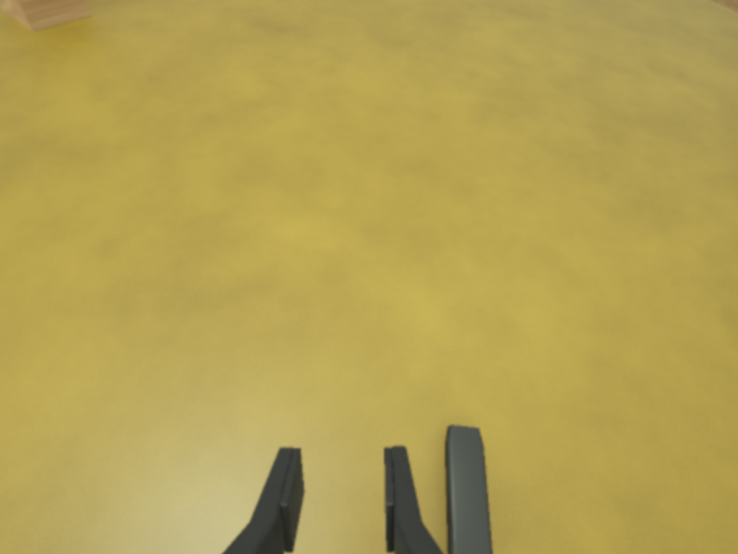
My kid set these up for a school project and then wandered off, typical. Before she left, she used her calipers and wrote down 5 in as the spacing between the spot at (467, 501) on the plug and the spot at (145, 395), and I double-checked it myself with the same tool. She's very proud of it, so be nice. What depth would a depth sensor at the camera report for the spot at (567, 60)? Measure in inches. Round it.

15 in

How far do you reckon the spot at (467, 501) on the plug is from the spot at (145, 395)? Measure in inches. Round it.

5 in

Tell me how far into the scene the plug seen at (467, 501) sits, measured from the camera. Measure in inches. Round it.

6 in

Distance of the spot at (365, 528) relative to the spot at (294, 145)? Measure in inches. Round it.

9 in

